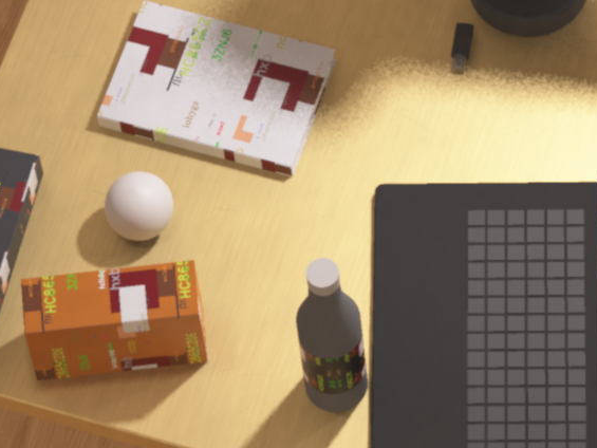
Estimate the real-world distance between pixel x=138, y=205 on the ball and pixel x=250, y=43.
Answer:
0.23 m
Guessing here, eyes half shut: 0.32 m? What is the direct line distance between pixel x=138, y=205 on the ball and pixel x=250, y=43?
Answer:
0.23 m
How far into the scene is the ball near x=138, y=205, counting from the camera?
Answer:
4.07 m
